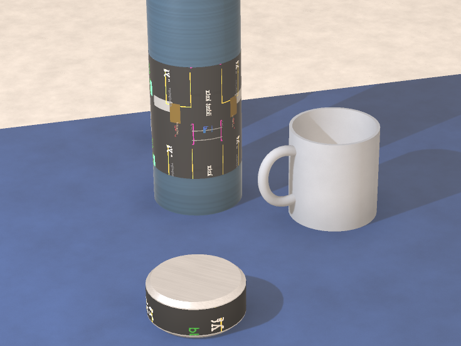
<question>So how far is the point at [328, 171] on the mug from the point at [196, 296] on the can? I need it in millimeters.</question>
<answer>A straight line from the point at [328, 171] on the mug to the point at [196, 296] on the can would be 208 mm long.</answer>
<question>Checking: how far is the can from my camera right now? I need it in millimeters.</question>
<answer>The can is at a depth of 1092 mm.</answer>
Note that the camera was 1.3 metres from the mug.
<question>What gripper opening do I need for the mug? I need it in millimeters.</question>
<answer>For the mug, the width is 119 mm.</answer>
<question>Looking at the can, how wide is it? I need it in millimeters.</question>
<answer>Measured across, the can comes to 88 mm.</answer>
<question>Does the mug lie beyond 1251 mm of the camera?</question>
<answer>yes</answer>
